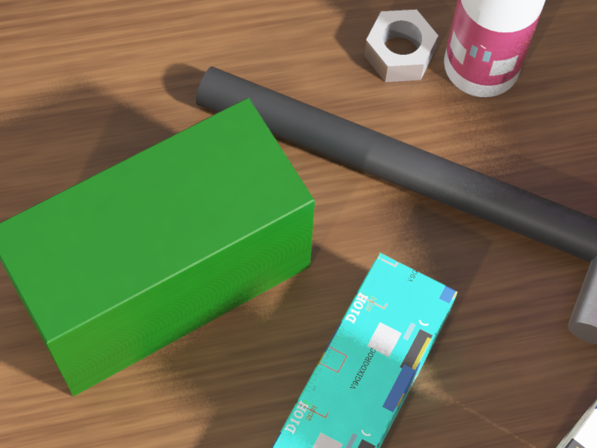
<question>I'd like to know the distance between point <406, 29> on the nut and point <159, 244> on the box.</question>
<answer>243 mm</answer>
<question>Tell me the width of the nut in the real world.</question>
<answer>41 mm</answer>
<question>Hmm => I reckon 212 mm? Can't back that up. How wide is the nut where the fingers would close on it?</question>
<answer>41 mm</answer>
